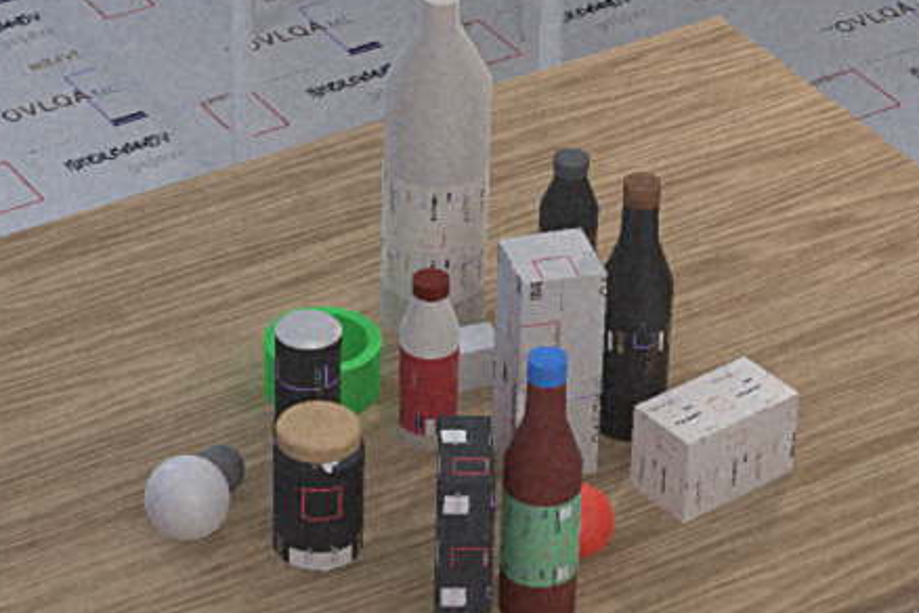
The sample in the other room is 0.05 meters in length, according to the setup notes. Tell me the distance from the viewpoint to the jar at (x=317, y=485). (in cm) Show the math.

Real span ≈ 13.1 cm
Edge pixels: (318, 402), (318, 569)
Apparent span = 569 - 402 = 167 px
Focal length ≈ 4250 px
Distance = focal length * real span / apparent span = 4250 * 13.1 / 167 = 333.4 cm
